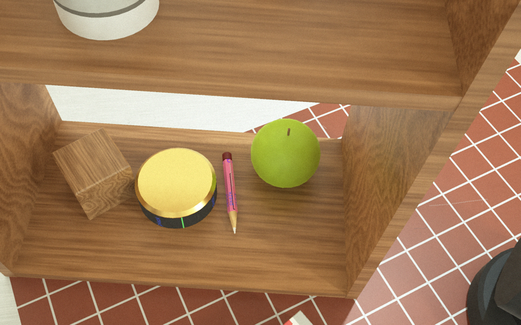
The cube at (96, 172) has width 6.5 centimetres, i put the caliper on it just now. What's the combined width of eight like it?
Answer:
That comes to 52 centimetres.
